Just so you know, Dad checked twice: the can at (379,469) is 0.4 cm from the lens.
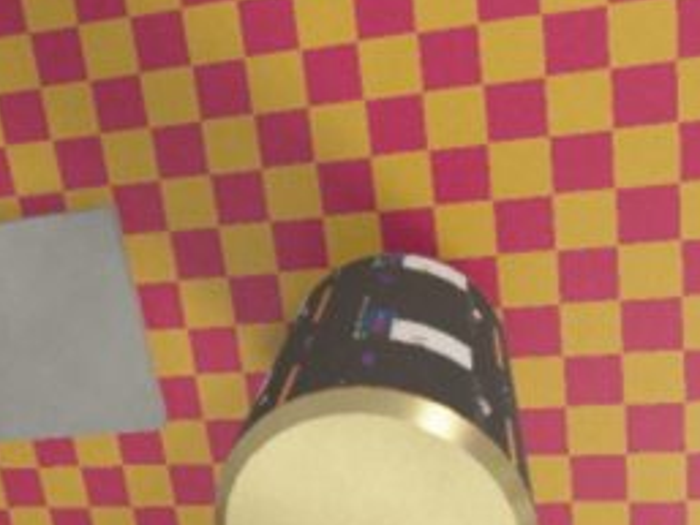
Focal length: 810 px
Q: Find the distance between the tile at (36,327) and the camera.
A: 29.6 cm.
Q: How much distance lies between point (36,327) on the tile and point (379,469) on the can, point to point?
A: 17.4 cm.
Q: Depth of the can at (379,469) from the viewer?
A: 0.4 cm can't be right. It looks like about 17.7 cm.
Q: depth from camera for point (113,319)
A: 29.1 cm.
